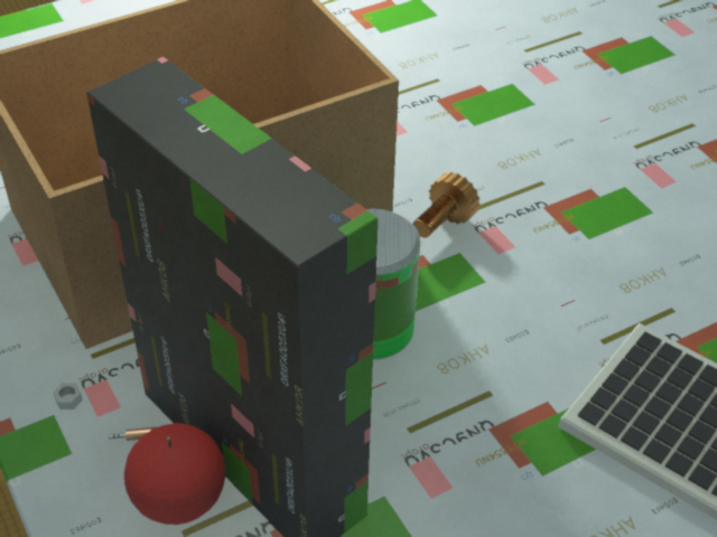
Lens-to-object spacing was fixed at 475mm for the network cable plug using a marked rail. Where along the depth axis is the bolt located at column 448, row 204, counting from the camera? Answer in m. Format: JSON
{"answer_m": 1.028}
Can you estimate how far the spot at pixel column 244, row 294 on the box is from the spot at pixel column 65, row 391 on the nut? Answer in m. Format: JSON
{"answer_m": 0.309}
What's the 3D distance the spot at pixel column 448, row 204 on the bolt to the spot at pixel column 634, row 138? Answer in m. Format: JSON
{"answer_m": 0.246}
